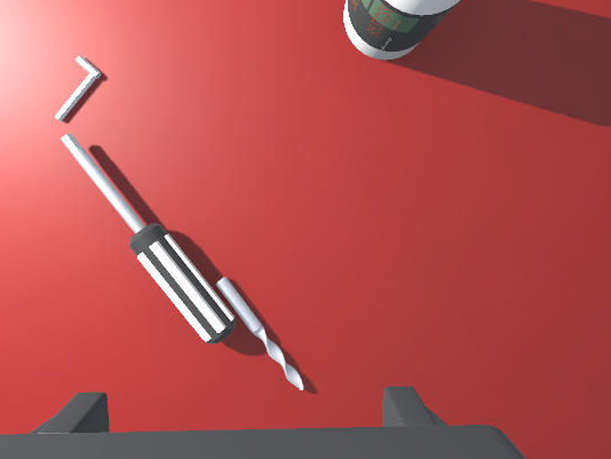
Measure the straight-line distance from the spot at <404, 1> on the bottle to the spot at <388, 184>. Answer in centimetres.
10.2 cm
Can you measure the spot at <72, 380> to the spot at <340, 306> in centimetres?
16.5 cm
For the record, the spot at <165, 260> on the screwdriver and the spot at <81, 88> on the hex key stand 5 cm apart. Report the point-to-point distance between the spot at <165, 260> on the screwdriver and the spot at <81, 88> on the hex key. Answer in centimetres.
5 cm
